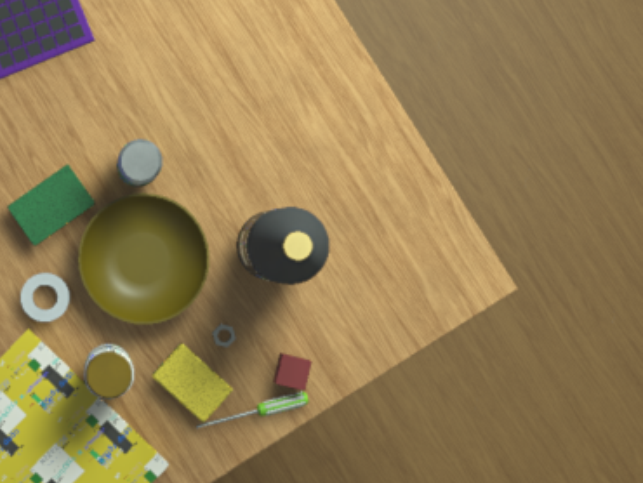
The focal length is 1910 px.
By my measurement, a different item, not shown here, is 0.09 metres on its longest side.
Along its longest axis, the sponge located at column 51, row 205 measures 0.09 metres.
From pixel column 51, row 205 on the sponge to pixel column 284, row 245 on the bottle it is 0.38 metres.
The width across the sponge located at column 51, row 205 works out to 0.06 metres.
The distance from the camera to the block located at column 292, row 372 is 2.34 metres.
